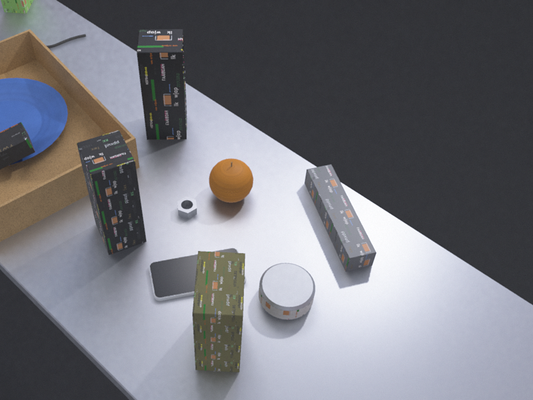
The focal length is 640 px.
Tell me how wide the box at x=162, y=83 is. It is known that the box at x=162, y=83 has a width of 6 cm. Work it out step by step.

Actual span = 6.0 cm (given)
There's nothing to calculate: the width is 6.0 cm.
